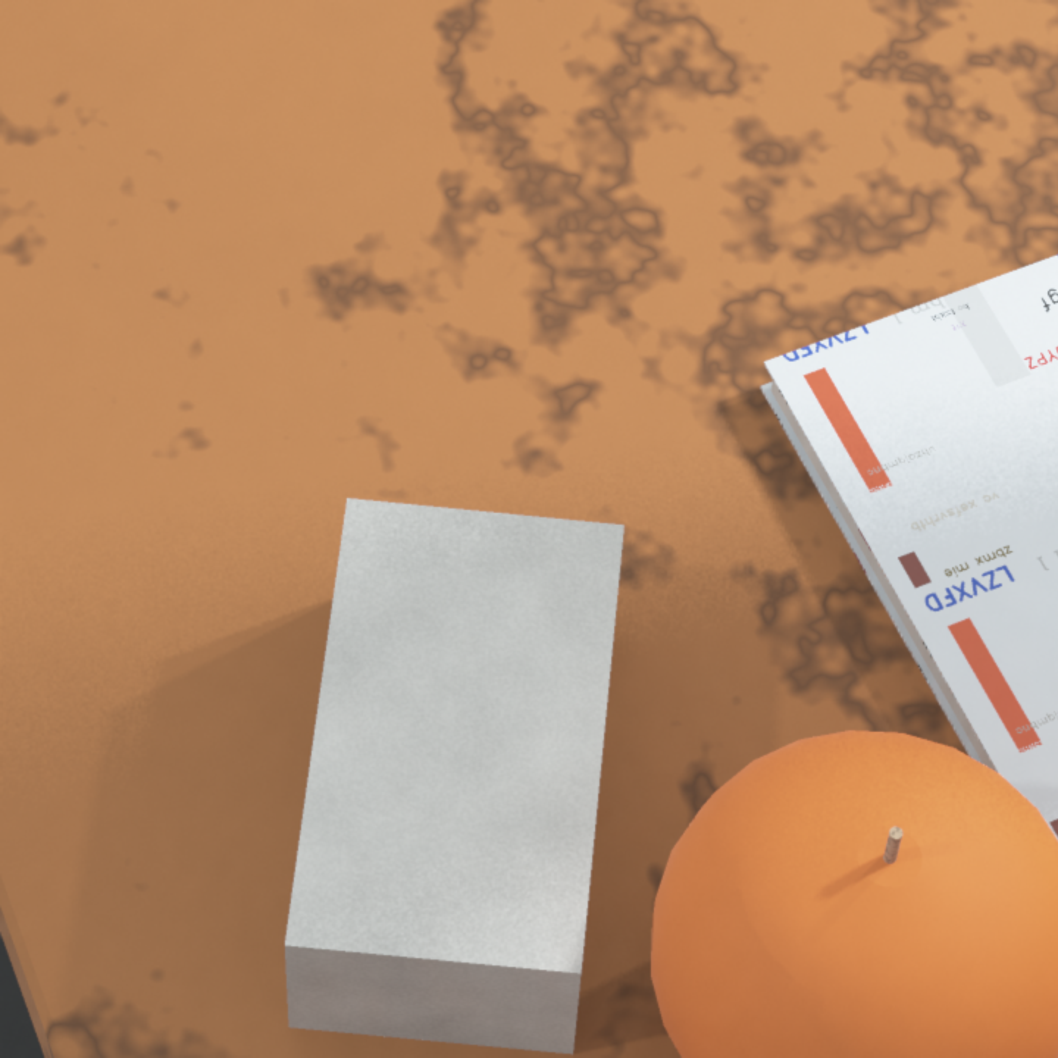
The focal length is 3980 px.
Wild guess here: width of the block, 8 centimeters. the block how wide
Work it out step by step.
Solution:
Distance ≈ 77.8 cm
Opposite edges: (310, 762), (596, 789)
Apparent span = √((596 − 310)² + (789 − 762)²) = 287 px
Physical span = distance × apparent span ÷ focal length = 77.8 × 287 ÷ 3980 = 5.6 cm
